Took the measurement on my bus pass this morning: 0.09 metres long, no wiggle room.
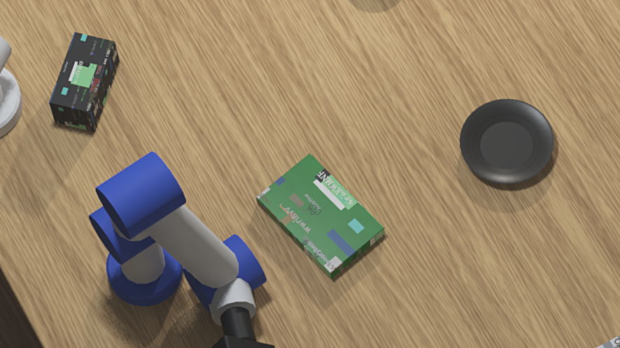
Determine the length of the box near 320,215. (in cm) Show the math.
Depth ≈ 447.5 cm
Endpoints: (282, 176), (359, 254)
Apparent size = √((359 - 282)² + (254 - 176)²) = 110 px
Focal length ≈ 2980 px
Actual size = depth × apparent size / focal length = 447.5 × 110 / 2980 = 16.5 cm
